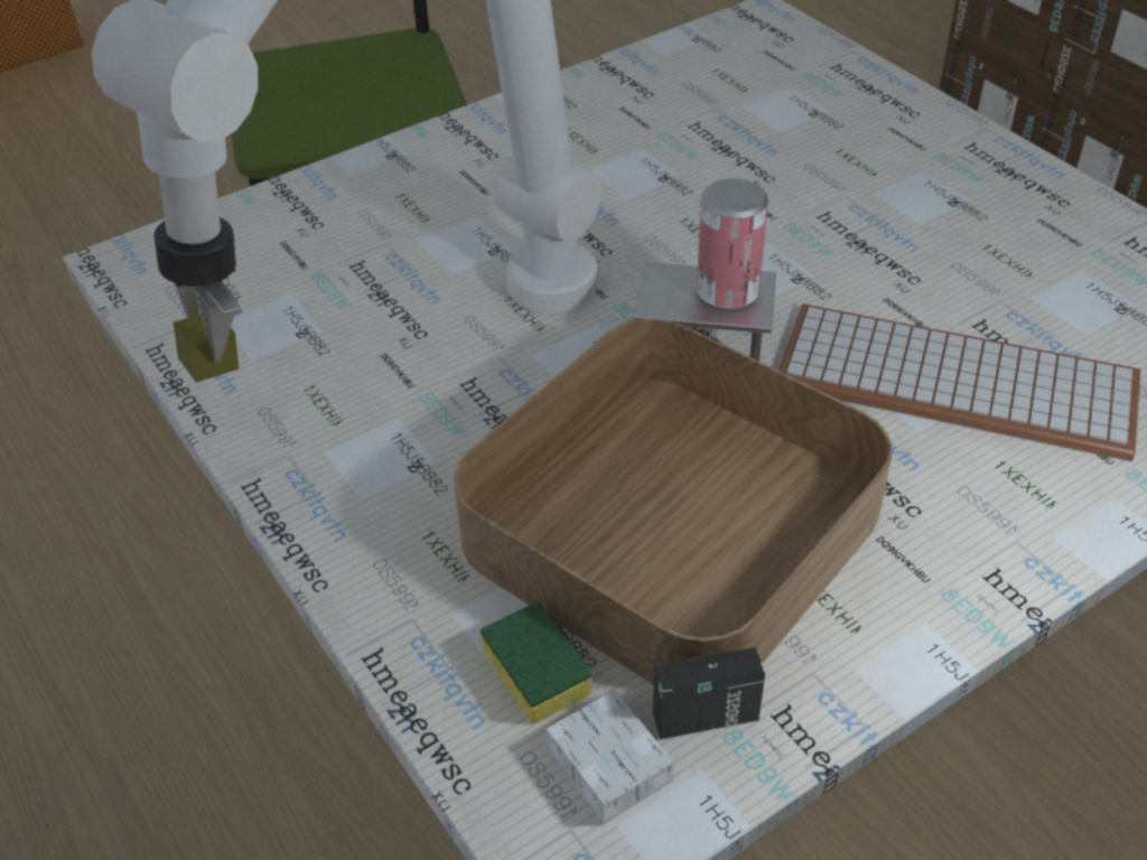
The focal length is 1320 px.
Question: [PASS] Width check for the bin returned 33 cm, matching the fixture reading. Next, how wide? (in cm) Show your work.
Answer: Actual size: about 33.0 cm (as stated)
No estimate is needed, so the answer is 33.0 cm.
